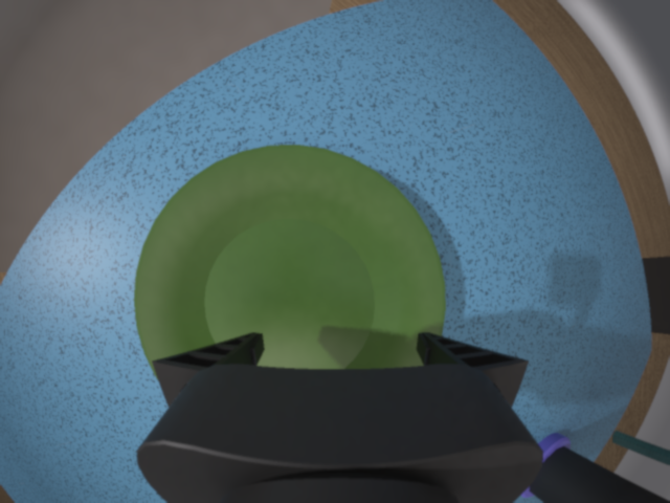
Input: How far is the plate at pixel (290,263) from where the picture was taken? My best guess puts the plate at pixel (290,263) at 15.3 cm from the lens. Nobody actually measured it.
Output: 16.4 cm
